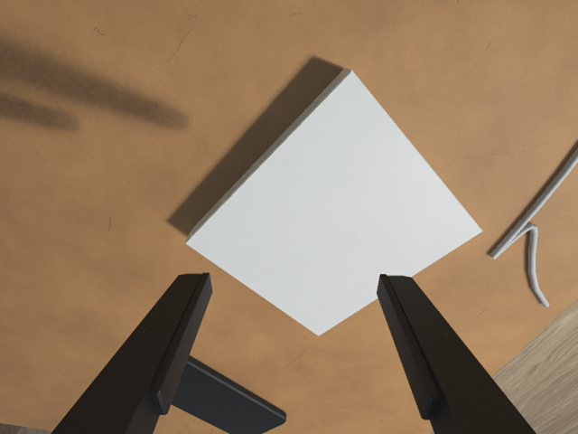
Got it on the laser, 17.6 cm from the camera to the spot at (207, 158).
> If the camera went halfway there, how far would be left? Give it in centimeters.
8.8 cm.
